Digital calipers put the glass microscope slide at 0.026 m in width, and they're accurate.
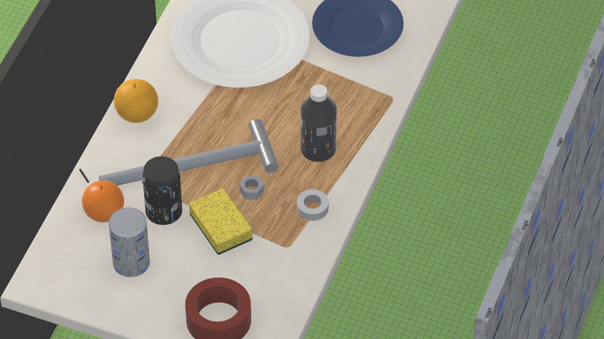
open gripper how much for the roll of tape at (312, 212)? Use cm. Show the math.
Distance from the camera ~ 424.2 cm
Edges: (297, 204), (328, 204)
Span in pixels = 328 - 297 = 31 px
Focal length ~ 2370 px
True span = distance from the camera * span in pixels / focal length = 424.2 * 31 / 2370 = 5.5 cm
